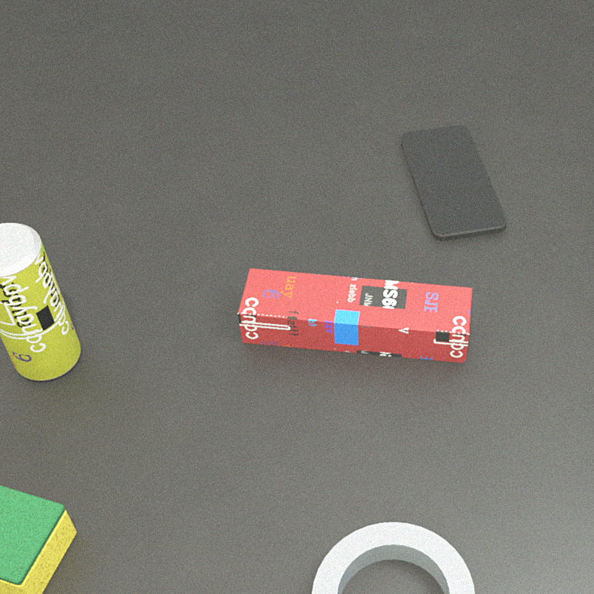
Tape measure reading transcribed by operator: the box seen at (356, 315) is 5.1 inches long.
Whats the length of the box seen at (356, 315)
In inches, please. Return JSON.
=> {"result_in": 5.1}
